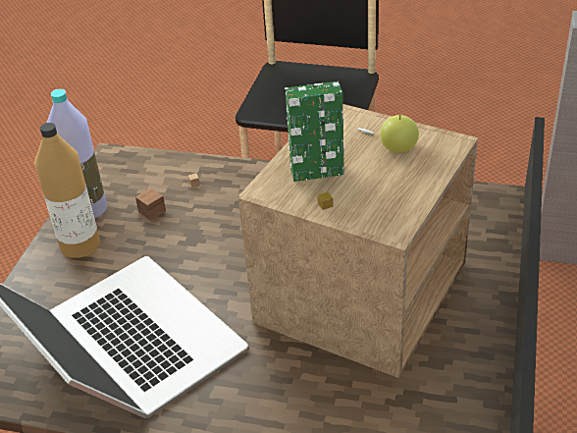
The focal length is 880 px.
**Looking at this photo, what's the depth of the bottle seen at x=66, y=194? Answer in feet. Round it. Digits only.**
6

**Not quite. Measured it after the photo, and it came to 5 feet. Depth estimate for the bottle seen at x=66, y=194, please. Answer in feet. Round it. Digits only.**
5

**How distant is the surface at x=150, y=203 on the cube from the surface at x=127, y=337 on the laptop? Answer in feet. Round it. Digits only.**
1

